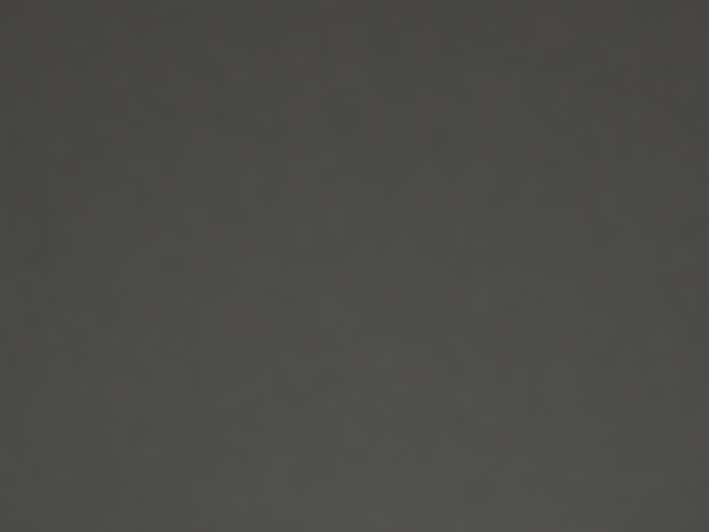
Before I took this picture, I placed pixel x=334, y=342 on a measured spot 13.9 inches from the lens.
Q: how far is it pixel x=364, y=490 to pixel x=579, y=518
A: roughly 2.2 inches
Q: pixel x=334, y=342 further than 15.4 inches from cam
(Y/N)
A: N
